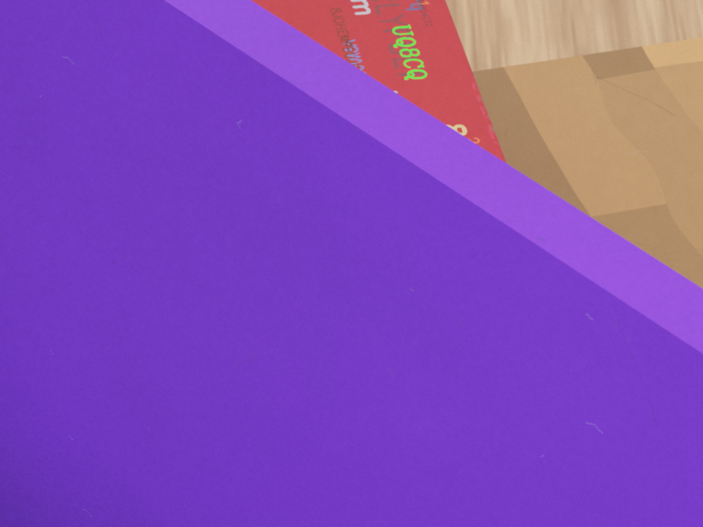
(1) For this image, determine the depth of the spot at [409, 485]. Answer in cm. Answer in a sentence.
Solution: The spot at [409, 485] sits 25.4 cm from the camera.
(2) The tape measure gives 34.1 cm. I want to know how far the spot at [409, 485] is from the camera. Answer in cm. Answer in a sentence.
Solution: The distance from the camera to the spot at [409, 485] is 34.1 cm.
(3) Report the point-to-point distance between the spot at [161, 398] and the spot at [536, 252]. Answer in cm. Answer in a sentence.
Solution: In the real scene, the spot at [161, 398] and the spot at [536, 252] are separated by 11.1 cm, point to point.
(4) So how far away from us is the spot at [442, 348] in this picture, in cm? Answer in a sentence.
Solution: The spot at [442, 348] has a depth from the camera of 31.8 cm.
